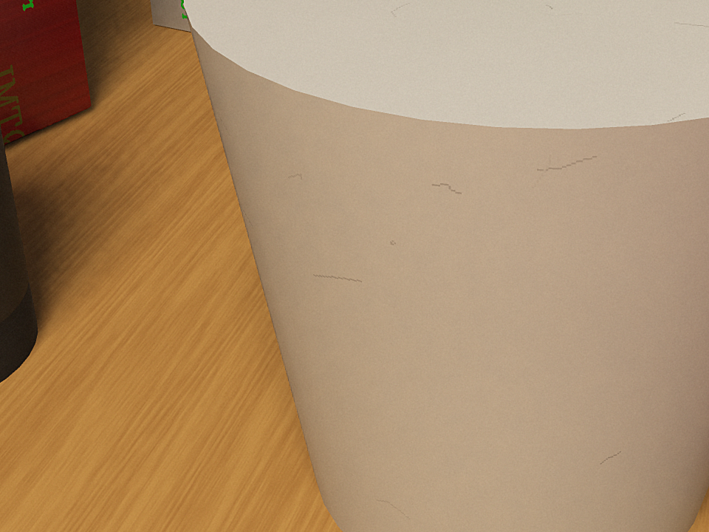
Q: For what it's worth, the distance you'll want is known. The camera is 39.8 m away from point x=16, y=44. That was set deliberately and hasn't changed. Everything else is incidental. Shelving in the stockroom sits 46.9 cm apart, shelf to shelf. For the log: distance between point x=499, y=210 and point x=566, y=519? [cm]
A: Around 7.2 cm
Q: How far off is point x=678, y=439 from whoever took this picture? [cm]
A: Around 22 cm
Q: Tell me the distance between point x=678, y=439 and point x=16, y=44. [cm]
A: Around 26 cm
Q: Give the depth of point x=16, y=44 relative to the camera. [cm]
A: Roughly 39.8 cm. The 39.8 m figure must have the wrong number or unit.
